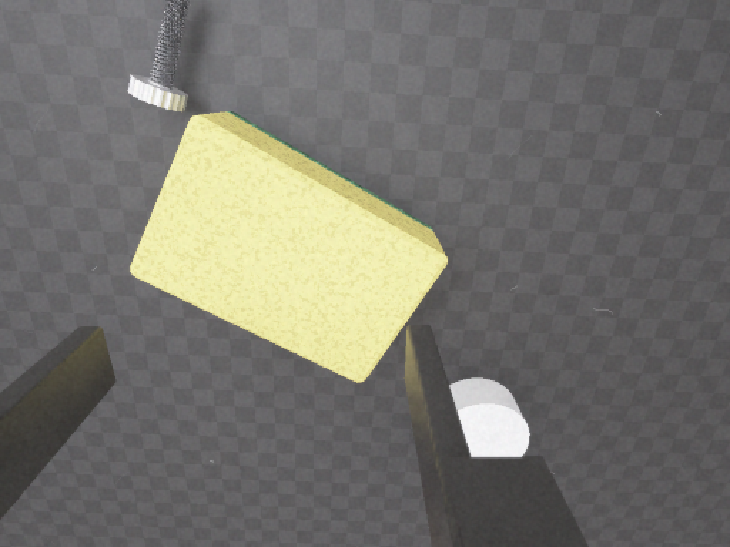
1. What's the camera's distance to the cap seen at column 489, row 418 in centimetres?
about 20.3 cm
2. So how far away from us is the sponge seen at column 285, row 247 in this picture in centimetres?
about 15 cm
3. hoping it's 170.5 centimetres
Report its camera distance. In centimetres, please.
about 15 cm
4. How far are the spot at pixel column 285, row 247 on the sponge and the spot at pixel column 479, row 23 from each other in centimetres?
about 10.8 cm
